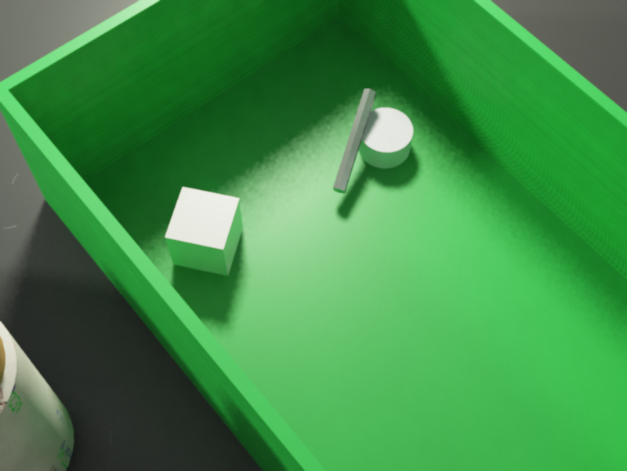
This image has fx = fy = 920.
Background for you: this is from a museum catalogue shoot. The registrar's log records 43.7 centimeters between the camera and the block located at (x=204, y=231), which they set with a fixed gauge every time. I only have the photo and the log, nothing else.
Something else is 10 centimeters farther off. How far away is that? 53.7 centimeters
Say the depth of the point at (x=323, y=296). 45.2 centimeters
